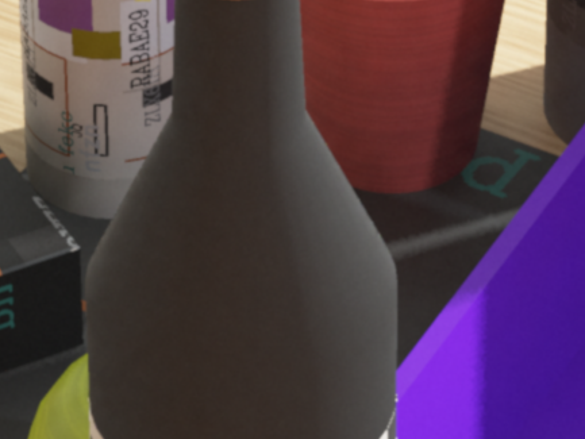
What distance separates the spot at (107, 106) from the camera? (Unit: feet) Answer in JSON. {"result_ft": 6}
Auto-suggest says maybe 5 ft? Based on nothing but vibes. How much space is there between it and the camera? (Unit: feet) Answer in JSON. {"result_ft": 6}
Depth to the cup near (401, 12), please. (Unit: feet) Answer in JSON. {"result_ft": 6}
